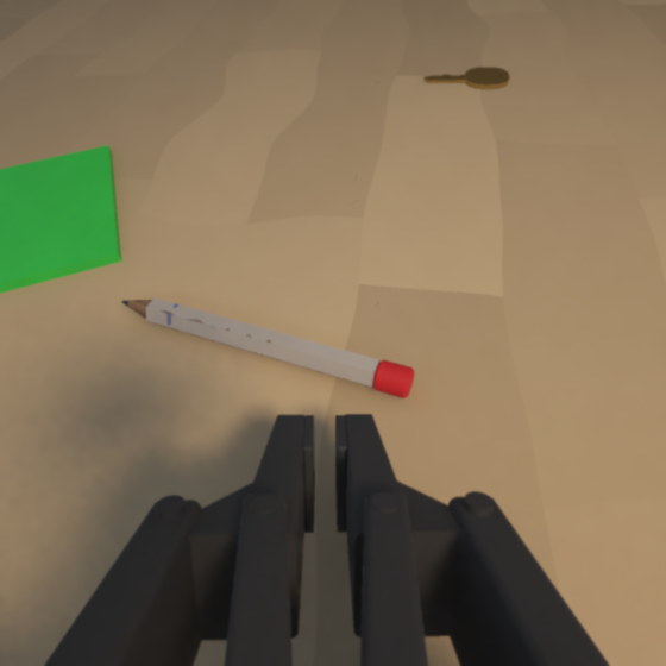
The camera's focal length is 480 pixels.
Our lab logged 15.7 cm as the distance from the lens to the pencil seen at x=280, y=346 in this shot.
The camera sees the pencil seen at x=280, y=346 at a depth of 15.7 cm.
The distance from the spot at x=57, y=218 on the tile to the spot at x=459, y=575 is 22.5 cm.
